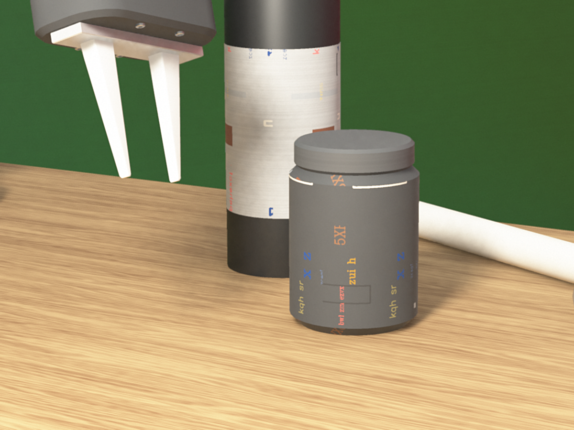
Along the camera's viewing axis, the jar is 37.7 in out.
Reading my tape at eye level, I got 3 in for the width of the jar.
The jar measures 3 in across.
